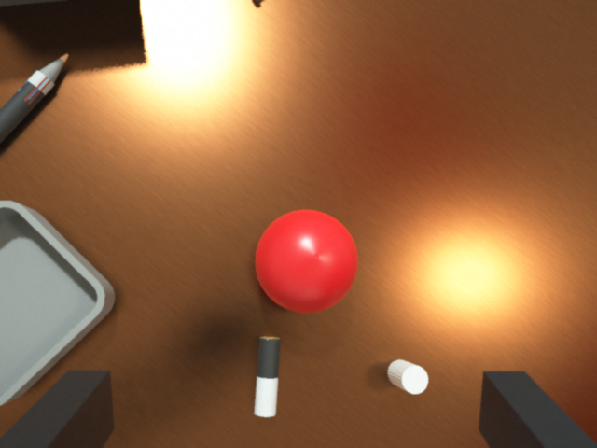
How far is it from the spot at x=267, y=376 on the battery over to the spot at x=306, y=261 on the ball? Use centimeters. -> 9.1 centimeters
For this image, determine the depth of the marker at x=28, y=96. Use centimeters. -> 31 centimeters
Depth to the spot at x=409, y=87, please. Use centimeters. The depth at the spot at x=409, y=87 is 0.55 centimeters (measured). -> 0.55 centimeters can't be right. It looks like about 36.9 centimeters.
